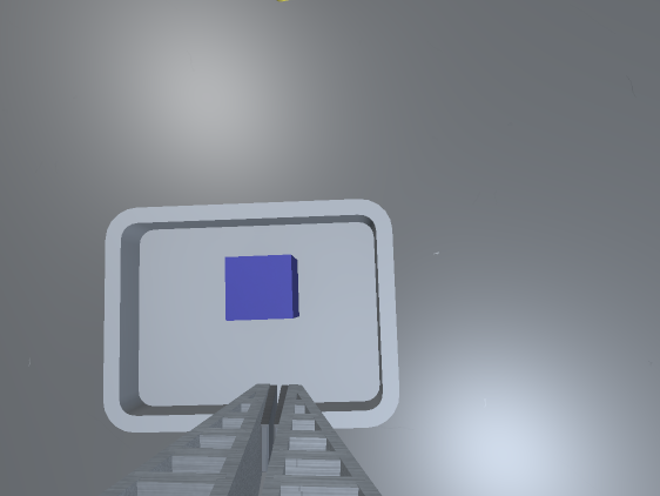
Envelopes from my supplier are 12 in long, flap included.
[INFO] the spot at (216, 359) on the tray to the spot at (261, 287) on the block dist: 2.2 in
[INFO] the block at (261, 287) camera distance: 9 in
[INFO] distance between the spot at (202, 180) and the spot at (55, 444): 6.4 in
